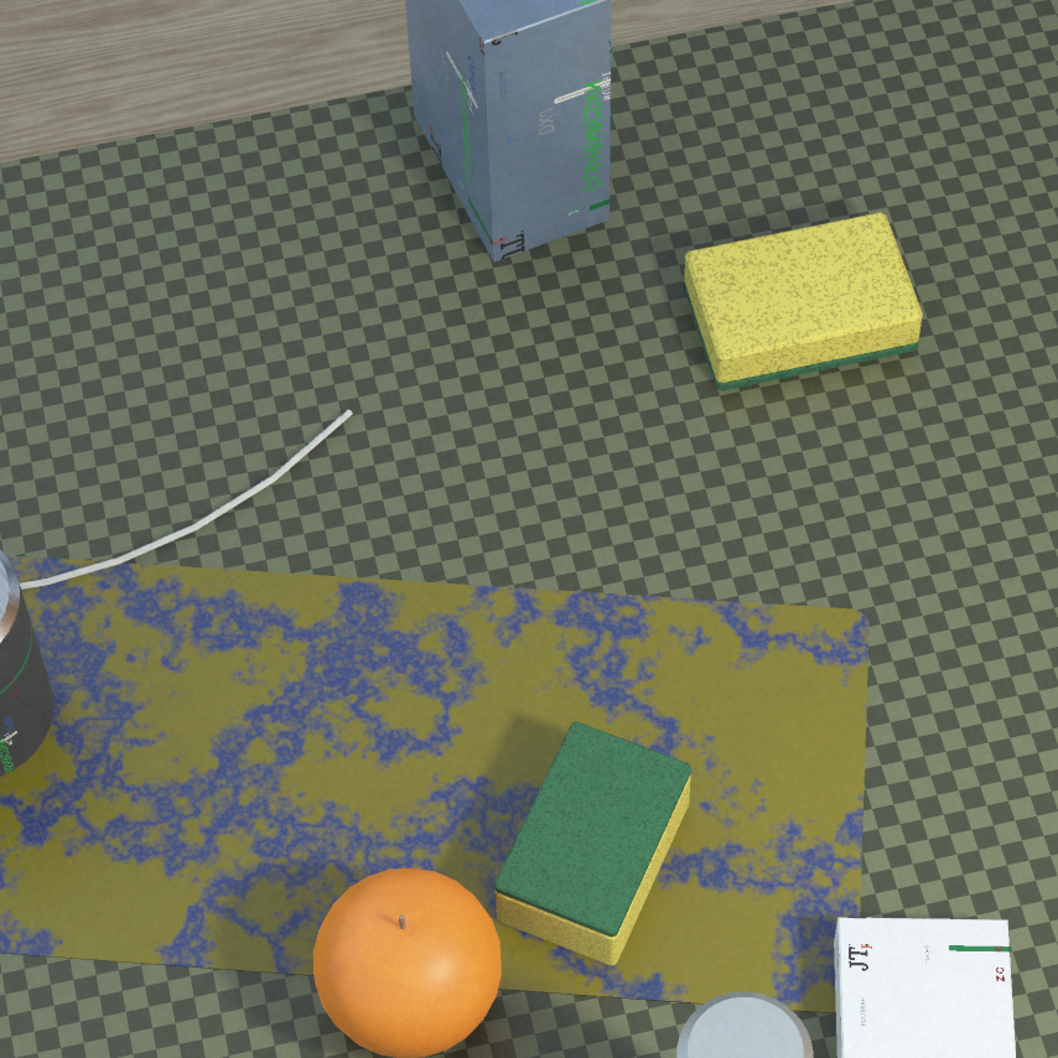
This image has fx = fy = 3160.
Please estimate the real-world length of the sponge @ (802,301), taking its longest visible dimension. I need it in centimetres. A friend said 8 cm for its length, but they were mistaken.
About 11 cm.

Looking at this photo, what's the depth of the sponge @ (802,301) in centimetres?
That's 154 cm.

